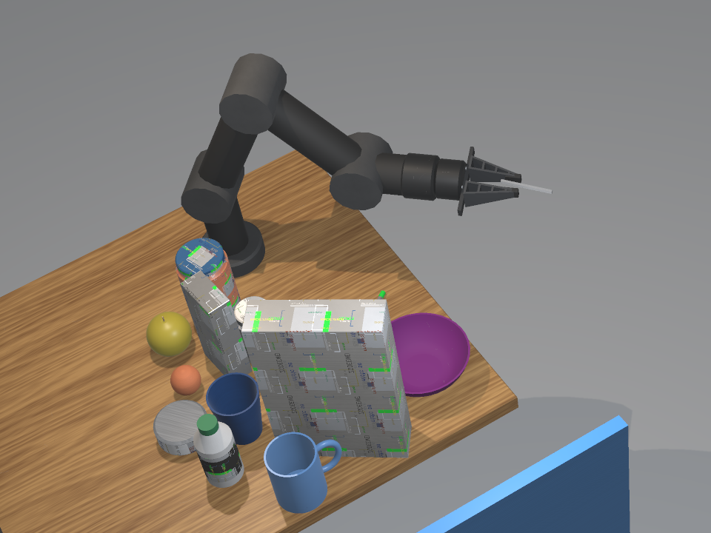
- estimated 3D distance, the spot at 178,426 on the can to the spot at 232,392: 0.3ft
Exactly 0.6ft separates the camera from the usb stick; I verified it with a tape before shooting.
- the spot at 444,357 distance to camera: 7.8ft
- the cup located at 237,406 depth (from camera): 7.7ft
